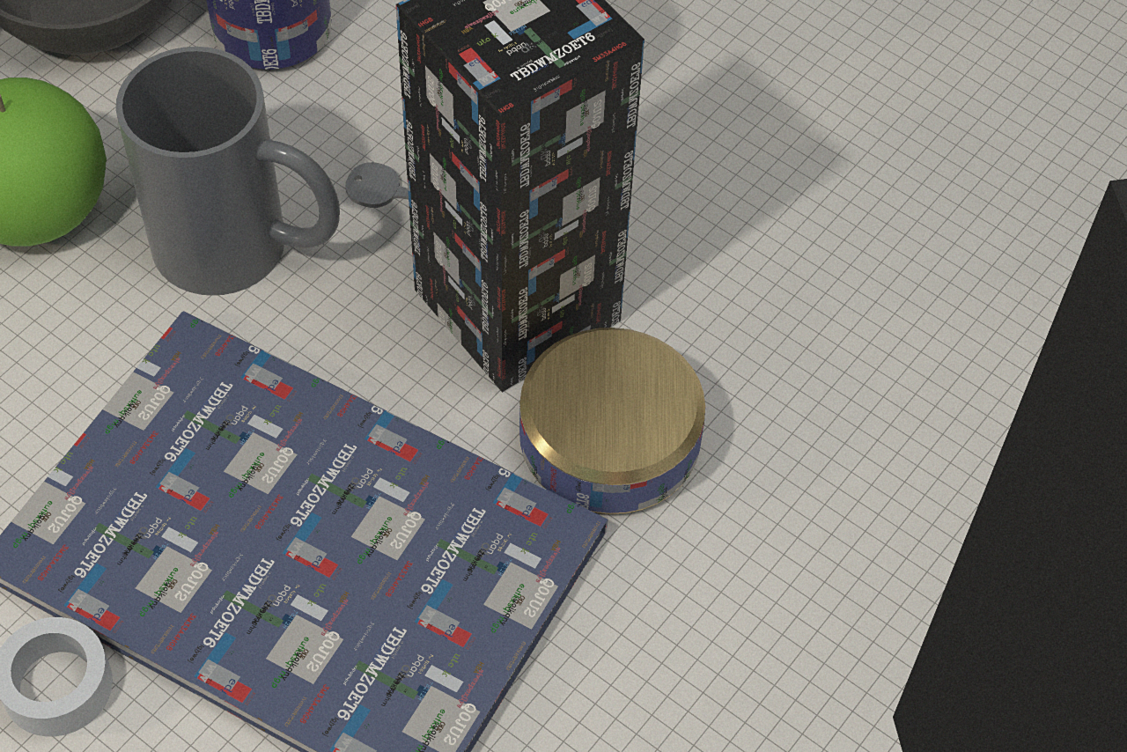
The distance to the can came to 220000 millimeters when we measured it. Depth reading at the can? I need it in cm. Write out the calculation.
220000 millimeters can't be right, so I'll go by the picture.
Real size ≈ 8.3 cm
Edge pixels: (519, 420), (703, 420)
Size in pixels = 703 - 519 = 184 px
Focal length ≈ 1970 px
Depth = focal length · real size / size in pixels = 1970 · 8.3 / 184 = 88.9 cm
